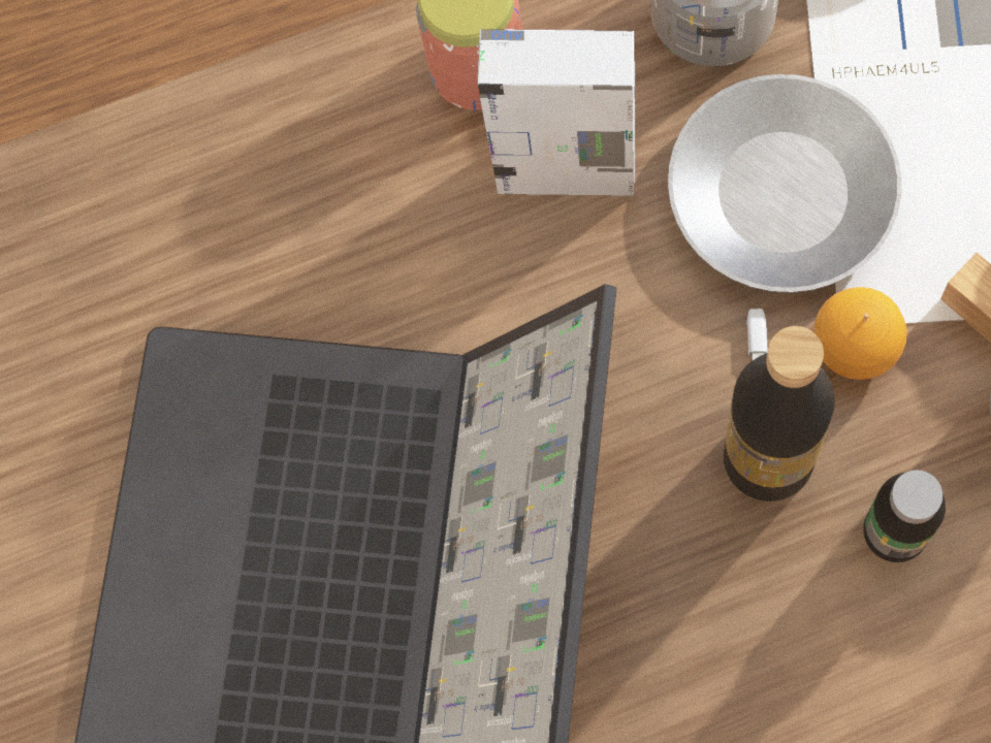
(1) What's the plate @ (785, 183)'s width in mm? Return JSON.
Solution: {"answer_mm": 155}
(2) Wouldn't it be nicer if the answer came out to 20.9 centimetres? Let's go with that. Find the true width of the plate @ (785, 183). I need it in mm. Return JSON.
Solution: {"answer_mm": 155}
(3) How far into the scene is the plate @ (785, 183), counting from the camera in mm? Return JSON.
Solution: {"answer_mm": 1336}
